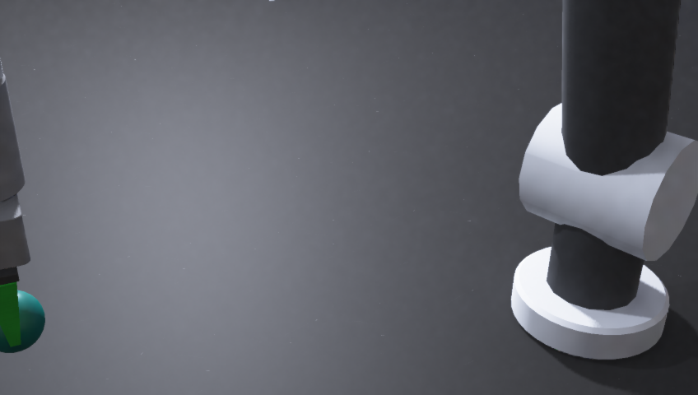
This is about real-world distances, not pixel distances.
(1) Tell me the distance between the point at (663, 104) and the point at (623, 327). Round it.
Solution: 20 centimeters.
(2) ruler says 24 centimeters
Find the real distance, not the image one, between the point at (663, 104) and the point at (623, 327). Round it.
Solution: 24 centimeters.
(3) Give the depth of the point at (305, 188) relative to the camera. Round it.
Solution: 118 centimeters.
